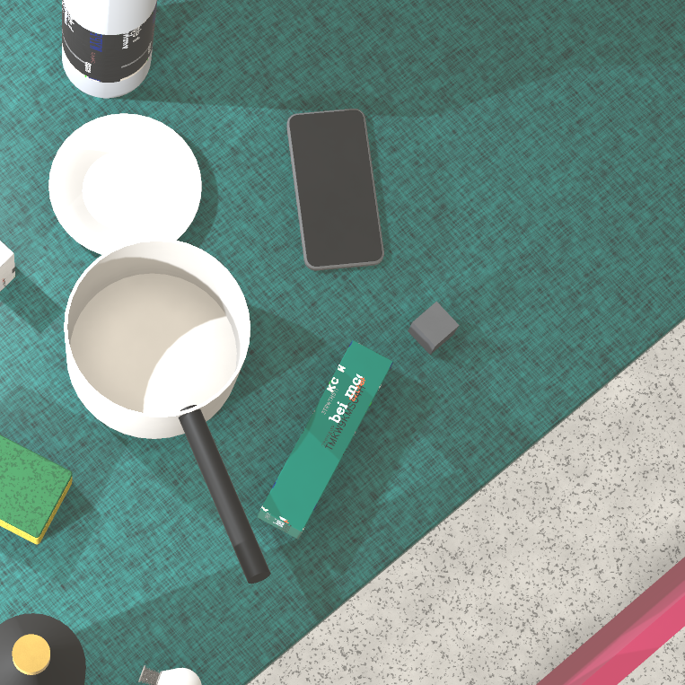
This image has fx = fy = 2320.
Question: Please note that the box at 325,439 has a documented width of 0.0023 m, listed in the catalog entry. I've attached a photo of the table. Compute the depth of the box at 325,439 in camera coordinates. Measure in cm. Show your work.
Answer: 0.0023 m can't be right, so I'll go by the picture.
Real span ≈ 4.3 cm
Endpoints: (305, 428), (346, 450)
Apparent span = √((346 - 305)² + (450 - 428)²) = 47 px
Distance from the camera = focal length × real span / apparent span = 2320 × 4.3 / 47 = 212.3 cm
